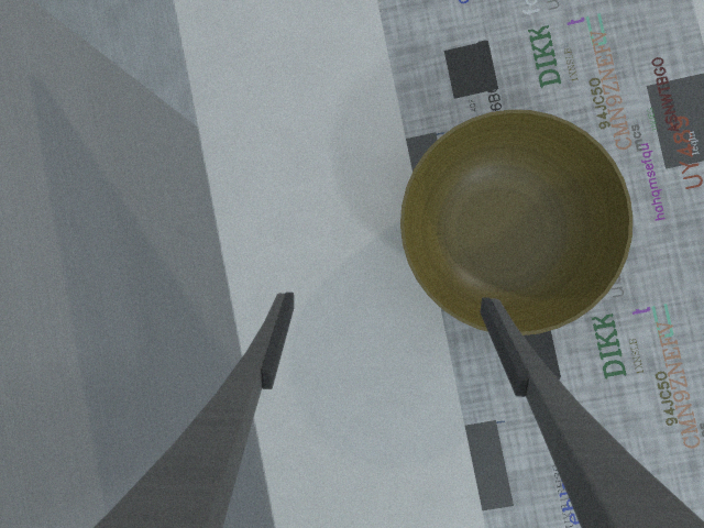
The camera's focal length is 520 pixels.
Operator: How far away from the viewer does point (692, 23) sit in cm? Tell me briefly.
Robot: Roughly 47.2 cm.
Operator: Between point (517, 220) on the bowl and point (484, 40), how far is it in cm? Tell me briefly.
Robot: It comes to 17.5 cm.
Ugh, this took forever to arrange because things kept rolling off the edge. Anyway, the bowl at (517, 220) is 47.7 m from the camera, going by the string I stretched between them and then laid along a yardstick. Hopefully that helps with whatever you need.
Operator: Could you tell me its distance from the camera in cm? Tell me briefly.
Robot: I think there's been a mix-up: it looks like 47.7 cm, not 47.7 m.
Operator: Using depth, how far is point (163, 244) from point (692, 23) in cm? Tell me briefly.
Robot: roughly 83.5 cm
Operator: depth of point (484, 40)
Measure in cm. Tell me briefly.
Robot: It's 48.9 cm away.
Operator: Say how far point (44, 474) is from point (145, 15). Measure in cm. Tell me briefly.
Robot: About 122.7 cm, straight-line.
